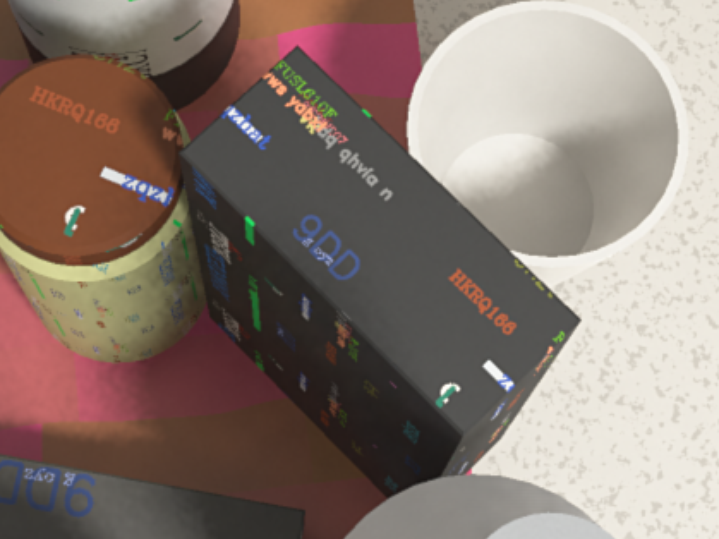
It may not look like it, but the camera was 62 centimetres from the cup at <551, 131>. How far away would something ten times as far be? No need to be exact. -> 620 centimetres
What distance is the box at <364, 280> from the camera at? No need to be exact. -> Approximately 43 centimetres
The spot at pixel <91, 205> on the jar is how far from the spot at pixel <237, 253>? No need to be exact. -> Approximately 4 centimetres
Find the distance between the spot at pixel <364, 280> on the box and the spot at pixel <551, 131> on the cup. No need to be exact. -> Approximately 20 centimetres
